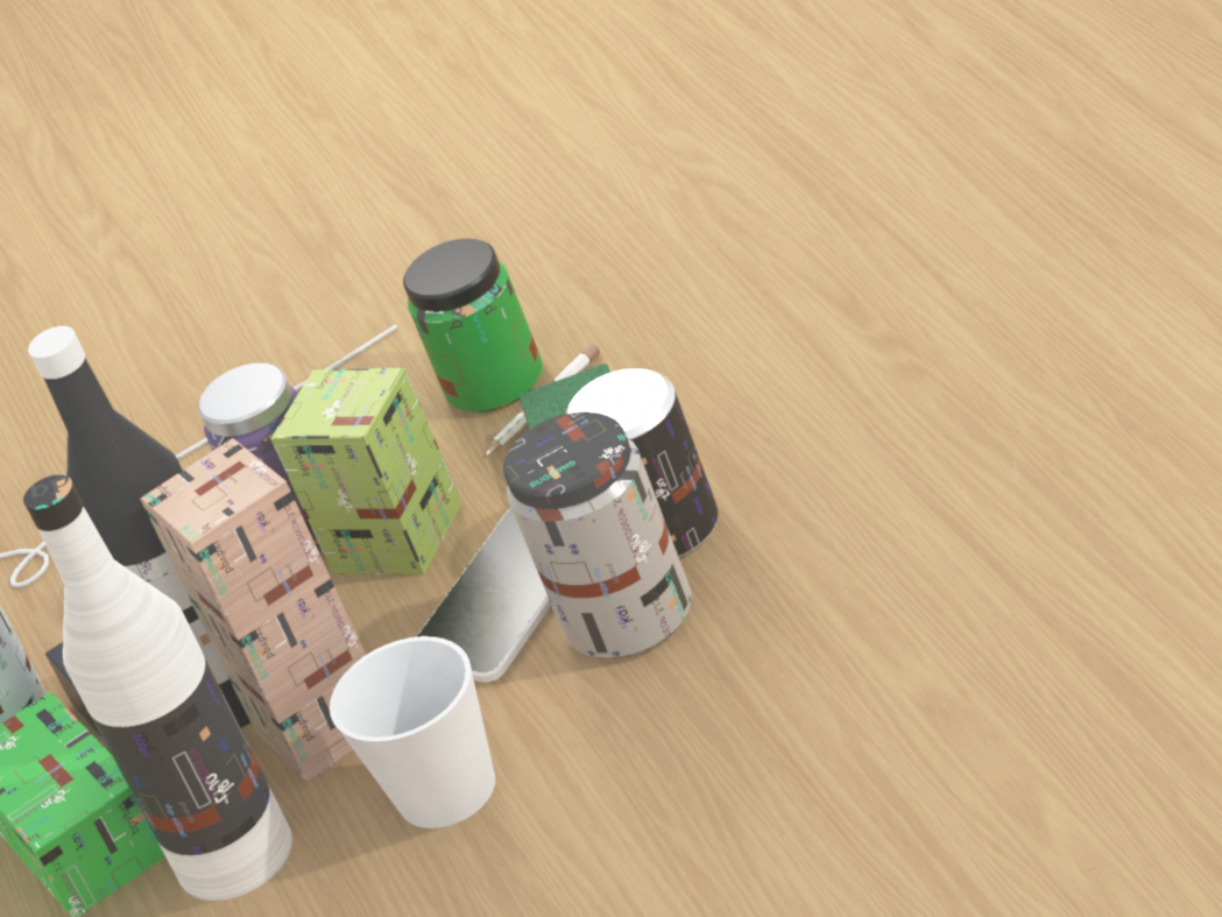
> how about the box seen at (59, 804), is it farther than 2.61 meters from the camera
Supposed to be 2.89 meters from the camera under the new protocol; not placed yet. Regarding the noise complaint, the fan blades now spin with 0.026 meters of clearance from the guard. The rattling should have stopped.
No.
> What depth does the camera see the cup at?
1.98 meters.
